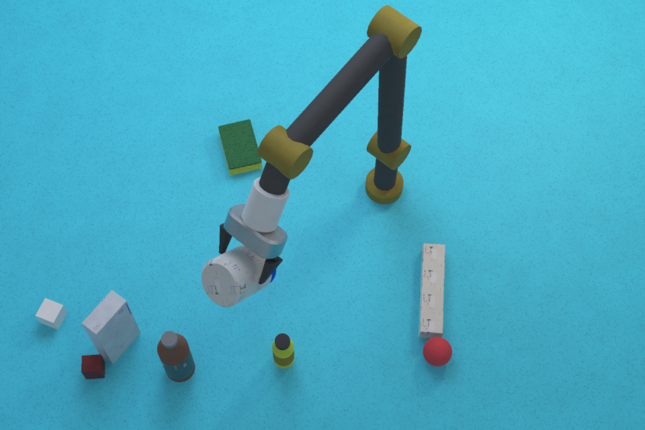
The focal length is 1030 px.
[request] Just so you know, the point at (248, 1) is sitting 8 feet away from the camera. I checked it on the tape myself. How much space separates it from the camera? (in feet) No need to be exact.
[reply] 8
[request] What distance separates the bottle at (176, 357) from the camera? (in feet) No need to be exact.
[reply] 6
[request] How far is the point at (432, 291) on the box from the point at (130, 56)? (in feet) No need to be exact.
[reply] 3
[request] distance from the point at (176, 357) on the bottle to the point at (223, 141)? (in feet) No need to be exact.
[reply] 2
